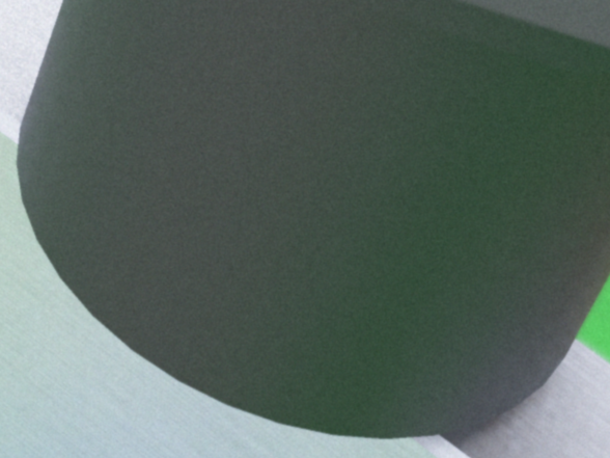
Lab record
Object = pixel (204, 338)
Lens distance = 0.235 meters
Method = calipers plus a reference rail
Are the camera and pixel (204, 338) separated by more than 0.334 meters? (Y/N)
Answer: N
